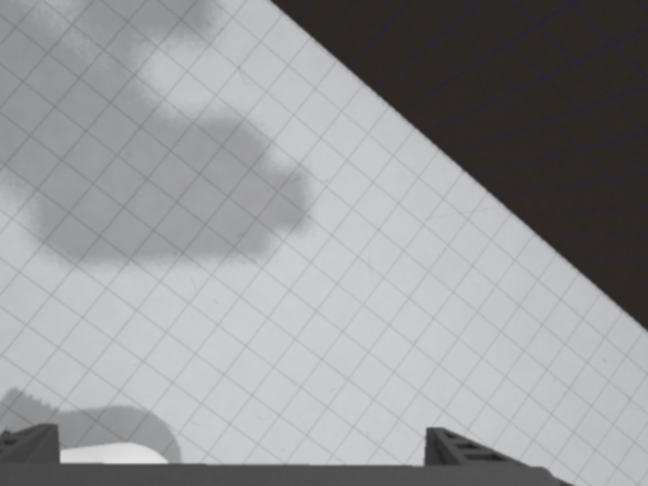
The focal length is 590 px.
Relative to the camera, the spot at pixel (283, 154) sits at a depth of 296 millimeters.
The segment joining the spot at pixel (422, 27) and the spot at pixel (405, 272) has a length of 555 millimeters.
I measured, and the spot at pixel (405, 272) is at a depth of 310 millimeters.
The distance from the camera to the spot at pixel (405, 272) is 310 millimeters.
